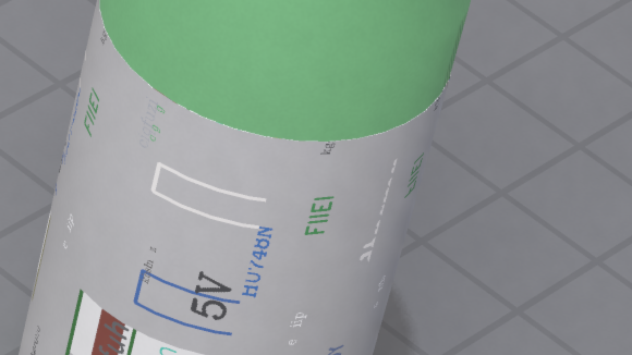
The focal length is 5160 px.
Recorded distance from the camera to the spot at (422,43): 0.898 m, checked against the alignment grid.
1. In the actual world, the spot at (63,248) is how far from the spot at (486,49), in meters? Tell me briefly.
Straight line: 0.186 m.
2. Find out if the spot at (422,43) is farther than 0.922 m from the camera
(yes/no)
no
